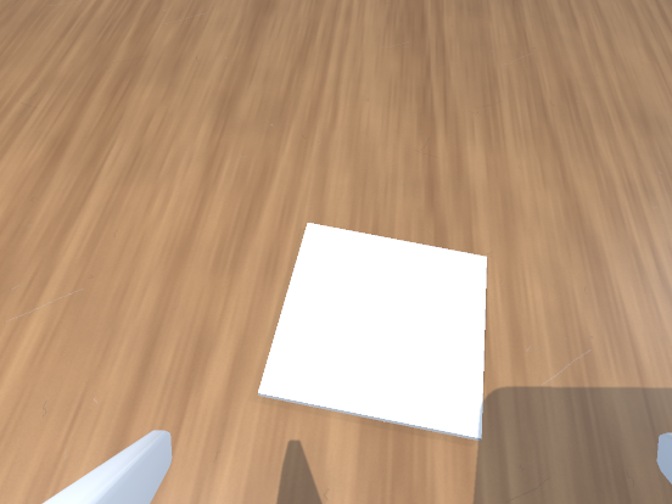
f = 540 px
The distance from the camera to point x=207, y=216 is 10.1 in.
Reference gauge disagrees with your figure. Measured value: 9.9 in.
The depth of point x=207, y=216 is 9.9 in.
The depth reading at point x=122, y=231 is 9.6 in.
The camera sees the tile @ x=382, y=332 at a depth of 8.6 in.
